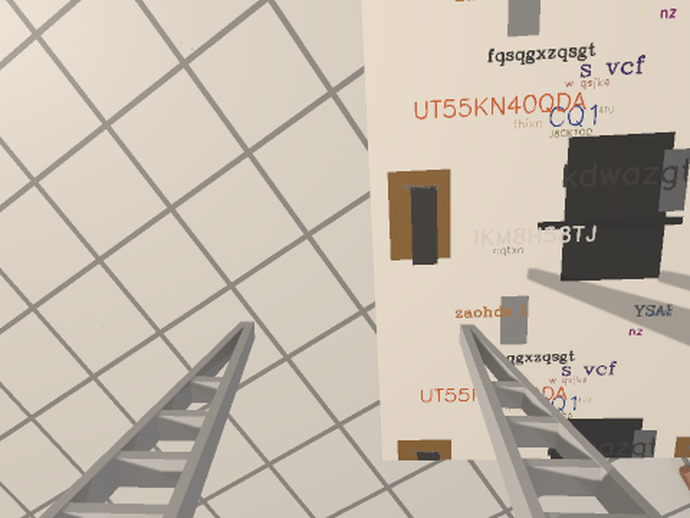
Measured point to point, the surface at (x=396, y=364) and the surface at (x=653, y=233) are 5 inches apart.
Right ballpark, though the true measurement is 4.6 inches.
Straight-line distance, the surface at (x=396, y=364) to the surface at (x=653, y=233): 4.6 inches.
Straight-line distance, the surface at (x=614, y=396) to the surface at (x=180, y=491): 8.7 inches.
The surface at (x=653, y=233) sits 8.9 inches from the camera.
